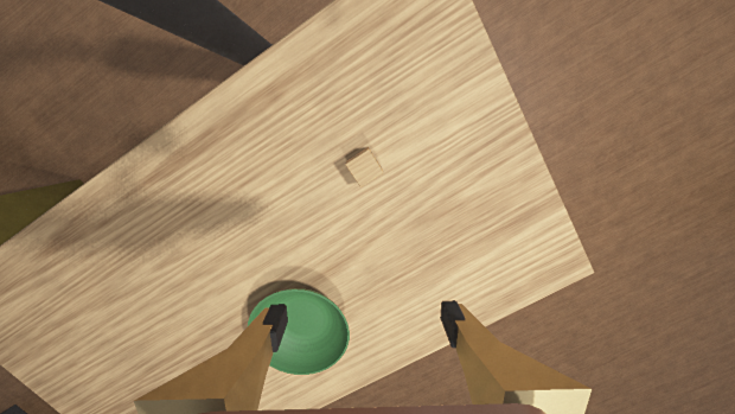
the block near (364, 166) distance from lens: 0.358 meters
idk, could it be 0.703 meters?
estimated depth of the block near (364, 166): 0.358 meters
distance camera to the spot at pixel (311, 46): 0.35 meters
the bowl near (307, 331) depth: 0.464 meters
